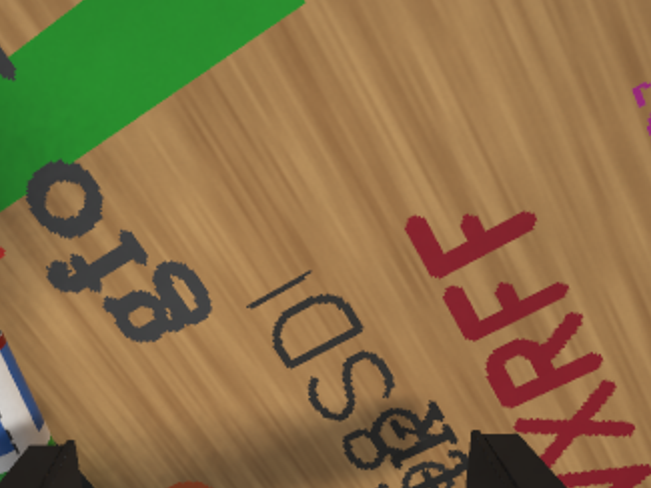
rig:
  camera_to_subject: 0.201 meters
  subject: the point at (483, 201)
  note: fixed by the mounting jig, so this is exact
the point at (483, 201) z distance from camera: 0.201 meters
